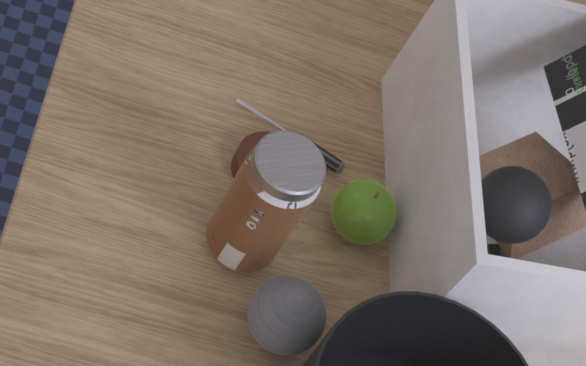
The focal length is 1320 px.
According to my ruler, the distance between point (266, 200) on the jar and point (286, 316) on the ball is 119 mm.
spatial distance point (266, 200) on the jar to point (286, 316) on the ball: 119 mm.
